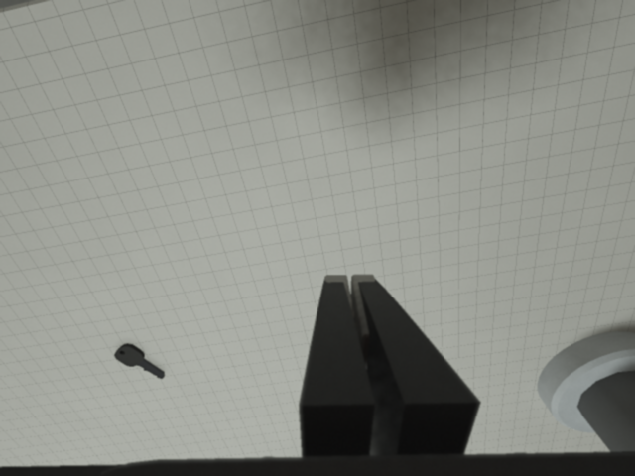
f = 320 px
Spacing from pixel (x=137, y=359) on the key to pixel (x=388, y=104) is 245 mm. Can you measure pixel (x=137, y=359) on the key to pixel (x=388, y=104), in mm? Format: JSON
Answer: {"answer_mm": 245}
